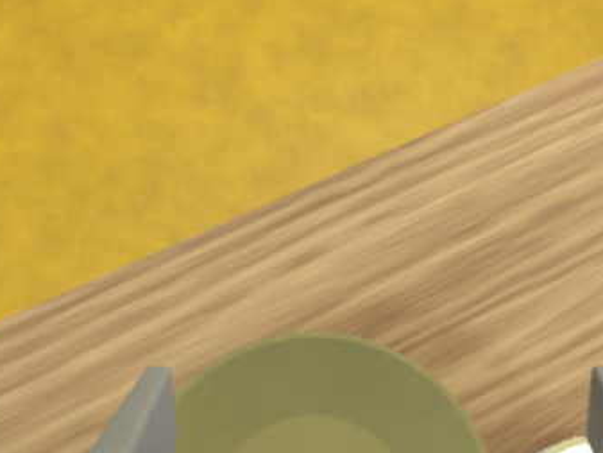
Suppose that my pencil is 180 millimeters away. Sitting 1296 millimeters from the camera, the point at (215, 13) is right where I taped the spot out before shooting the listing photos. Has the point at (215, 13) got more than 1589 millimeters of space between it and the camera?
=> No
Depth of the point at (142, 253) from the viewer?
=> 1159 millimeters.
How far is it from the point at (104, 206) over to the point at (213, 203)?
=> 136 millimeters
